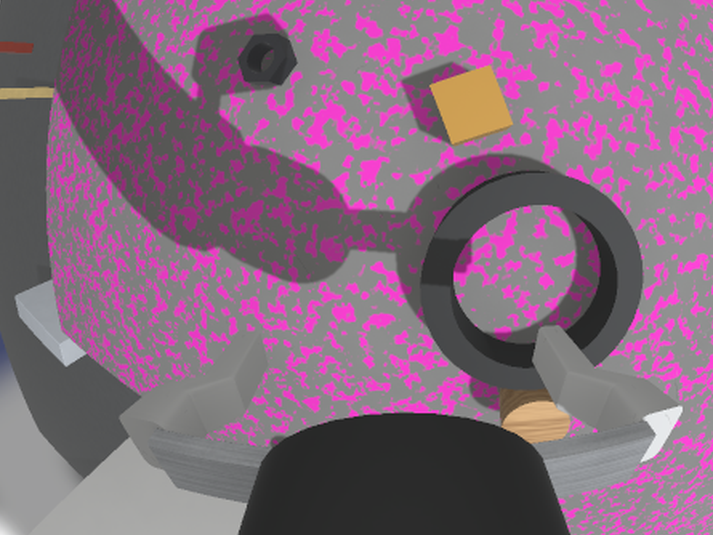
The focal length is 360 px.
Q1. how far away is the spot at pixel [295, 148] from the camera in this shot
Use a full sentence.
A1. Seen from the camera, the spot at pixel [295, 148] lies at a depth of 17.5 cm.

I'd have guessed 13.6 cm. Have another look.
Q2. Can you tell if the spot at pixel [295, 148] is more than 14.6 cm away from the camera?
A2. yes

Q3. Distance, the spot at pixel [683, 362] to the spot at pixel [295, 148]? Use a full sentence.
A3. A string stretched from the spot at pixel [683, 362] to the spot at pixel [295, 148] would measure 25.5 cm.

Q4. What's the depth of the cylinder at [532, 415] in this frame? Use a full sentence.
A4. The cylinder at [532, 415] sits 14.8 cm from the camera.

